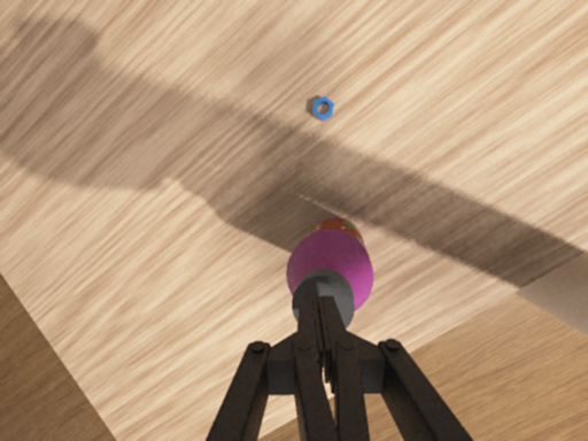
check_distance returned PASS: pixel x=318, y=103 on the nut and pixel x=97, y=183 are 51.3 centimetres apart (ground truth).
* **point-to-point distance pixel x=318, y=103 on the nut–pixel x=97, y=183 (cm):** 51.3
